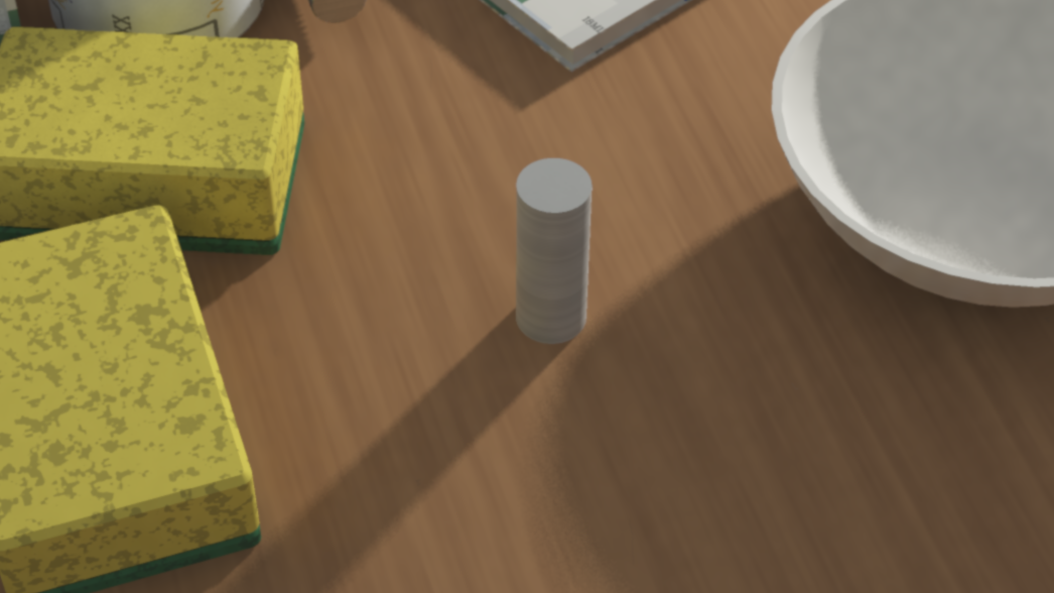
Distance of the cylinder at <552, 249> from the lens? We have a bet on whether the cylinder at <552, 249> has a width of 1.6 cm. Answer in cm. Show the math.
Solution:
Real size ≈ 2.1 cm
Endpoints: (516, 251), (588, 251)
Apparent size = 588 − 516 = 72 px
Focal length ≈ 2090 px
Depth = focal length × real size ÷ apparent size = 2090 × 2.1 ÷ 72 = 61.0 cm
